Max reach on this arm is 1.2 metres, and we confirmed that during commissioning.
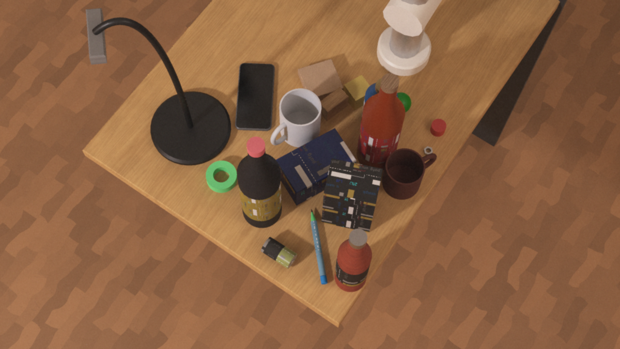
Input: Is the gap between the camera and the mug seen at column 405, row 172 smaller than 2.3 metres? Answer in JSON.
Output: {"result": true}
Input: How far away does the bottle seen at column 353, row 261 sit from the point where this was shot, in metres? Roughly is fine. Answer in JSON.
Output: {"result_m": 1.5}
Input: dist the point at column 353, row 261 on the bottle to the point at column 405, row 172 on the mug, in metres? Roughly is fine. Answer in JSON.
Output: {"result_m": 0.3}
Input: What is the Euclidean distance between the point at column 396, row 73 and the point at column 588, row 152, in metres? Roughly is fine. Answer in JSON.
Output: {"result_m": 1}
